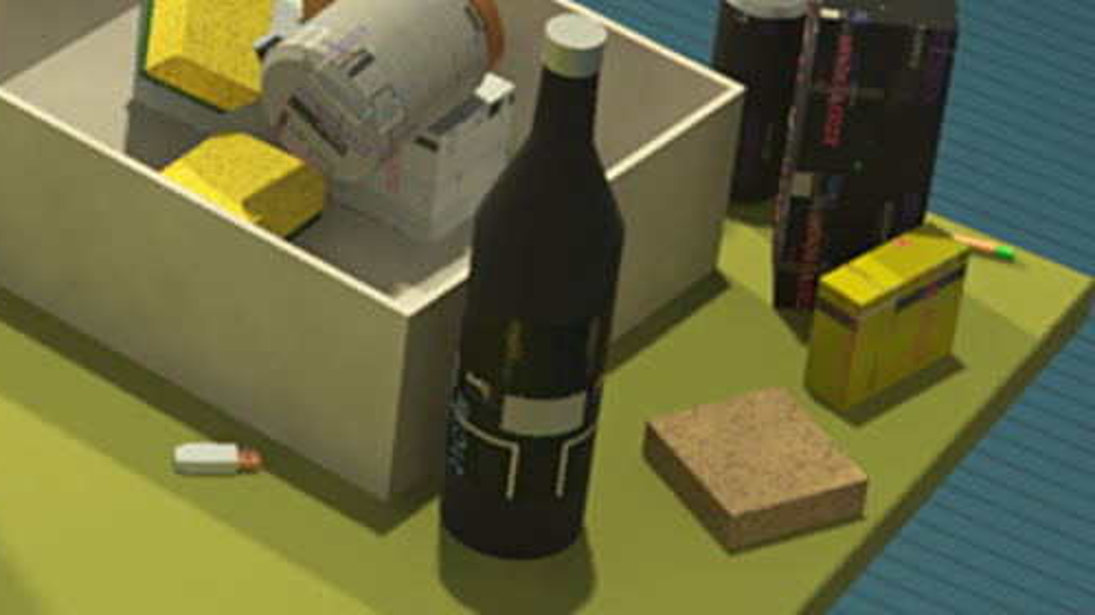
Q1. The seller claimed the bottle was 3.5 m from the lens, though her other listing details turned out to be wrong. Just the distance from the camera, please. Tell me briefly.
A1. Looks like 2.74 m.

